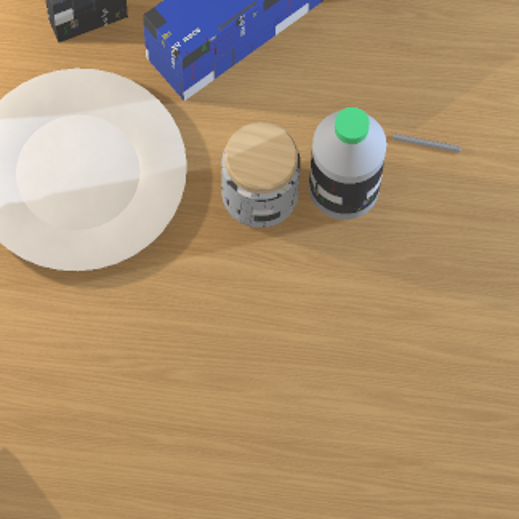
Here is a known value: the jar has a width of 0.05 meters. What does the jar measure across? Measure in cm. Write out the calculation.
True size = 5.0 cm (given)
There's nothing to calculate: the width is 5.0 cm.
